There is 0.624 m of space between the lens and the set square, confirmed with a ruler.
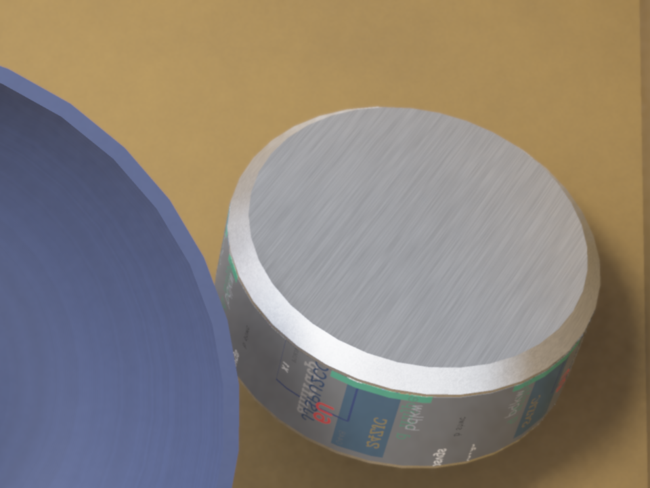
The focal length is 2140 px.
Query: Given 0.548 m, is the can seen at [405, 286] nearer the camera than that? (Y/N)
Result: Y
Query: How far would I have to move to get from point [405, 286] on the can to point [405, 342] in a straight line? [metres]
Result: Around 0.016 m.
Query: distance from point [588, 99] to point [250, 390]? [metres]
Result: It's about 0.125 m.
